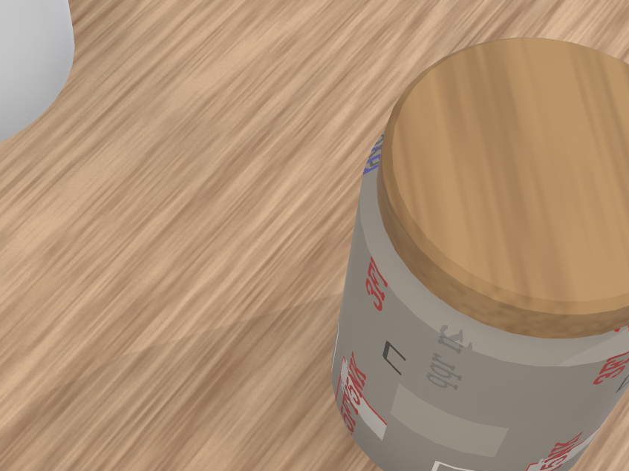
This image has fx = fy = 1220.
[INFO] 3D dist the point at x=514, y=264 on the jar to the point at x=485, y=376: 32 mm
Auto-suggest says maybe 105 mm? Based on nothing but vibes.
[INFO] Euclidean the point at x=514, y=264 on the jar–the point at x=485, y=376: 32 mm
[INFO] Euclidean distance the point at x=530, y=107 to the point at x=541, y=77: 9 mm
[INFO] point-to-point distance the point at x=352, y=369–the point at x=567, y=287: 87 mm
